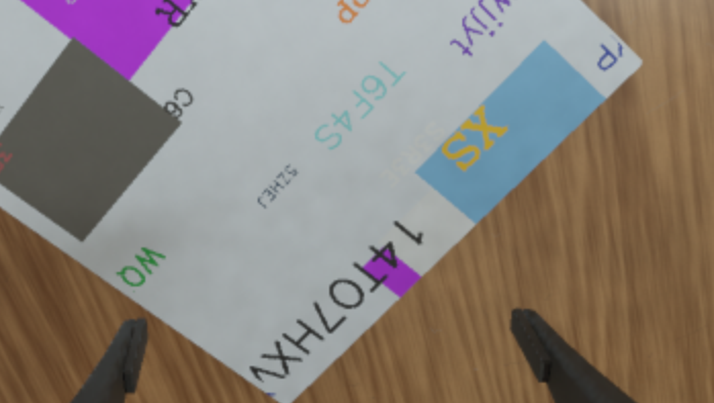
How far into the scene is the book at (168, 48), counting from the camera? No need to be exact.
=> 9 inches
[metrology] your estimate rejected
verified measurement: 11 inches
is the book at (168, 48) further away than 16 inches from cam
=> nope
